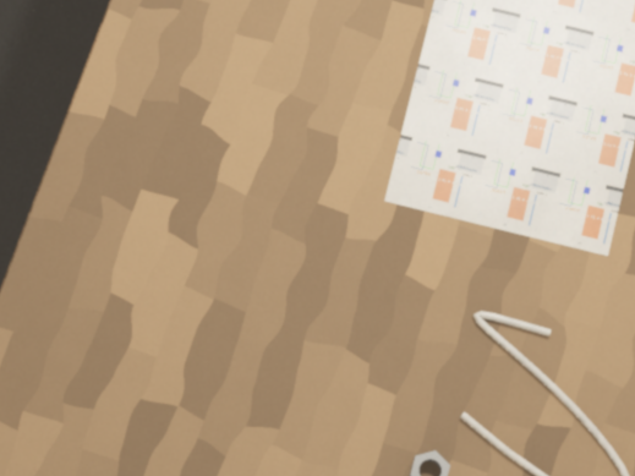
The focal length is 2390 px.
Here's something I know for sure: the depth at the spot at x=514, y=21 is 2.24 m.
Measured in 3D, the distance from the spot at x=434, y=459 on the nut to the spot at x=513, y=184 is 0.27 m.
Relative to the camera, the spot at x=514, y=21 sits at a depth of 2.24 m.
